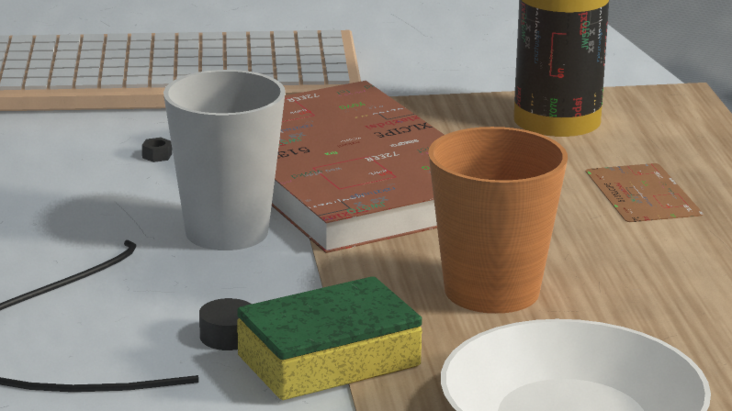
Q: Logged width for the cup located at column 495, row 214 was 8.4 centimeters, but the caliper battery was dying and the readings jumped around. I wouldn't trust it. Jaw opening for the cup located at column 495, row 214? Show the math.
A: Depth ~ 117.5 cm
Edges: (435, 207), (552, 231)
Span in the image = sqrt((552 - 435)**2 + (231 - 207)**2) = 119 px
Focal length ~ 1980 px
True span = depth * span in the image / focal length = 117.5 * 119 / 1980 = 7.1 cm
